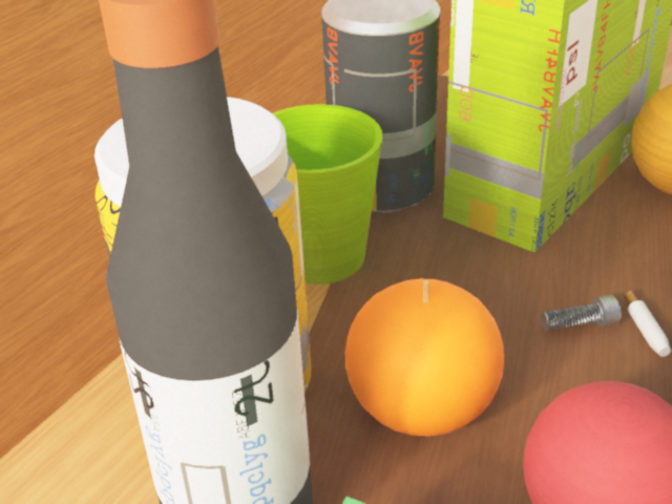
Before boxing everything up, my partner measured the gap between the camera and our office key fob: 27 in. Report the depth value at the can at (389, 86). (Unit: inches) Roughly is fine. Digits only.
20
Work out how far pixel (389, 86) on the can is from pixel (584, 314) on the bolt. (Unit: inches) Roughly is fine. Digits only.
6
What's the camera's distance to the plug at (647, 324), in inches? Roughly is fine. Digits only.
18
